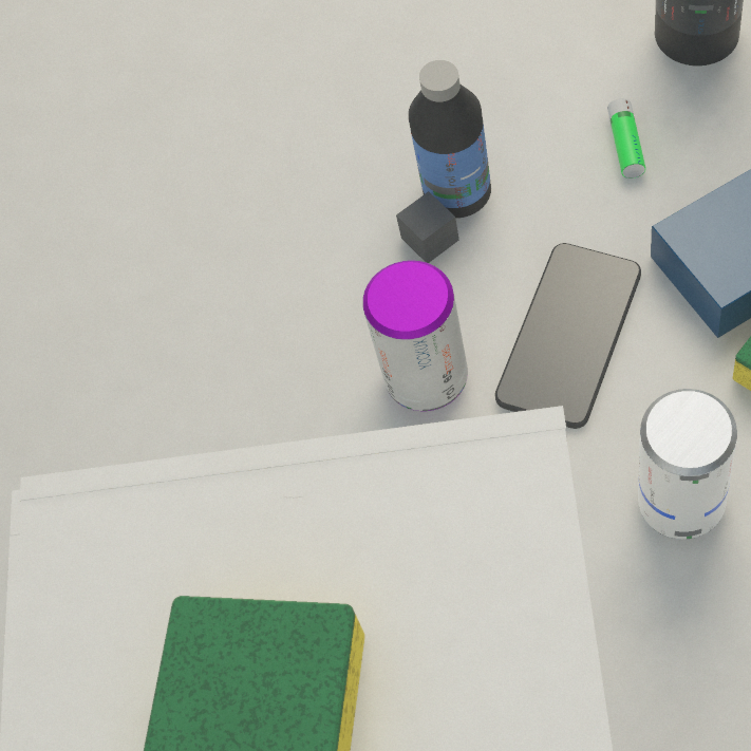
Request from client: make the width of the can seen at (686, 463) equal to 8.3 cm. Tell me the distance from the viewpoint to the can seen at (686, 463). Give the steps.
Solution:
Real size ≈ 6.3 cm
Edge pixels: (639, 461), (732, 466)
Size in pixels = sqrt((732 - 639)^2 + (466 - 461)^2) = 93 px
Focal length ≈ 1490 px
Distance from the camera = focal length * real size / size in pixels = 1490 * 6.3 / 93 = 100.9 cm
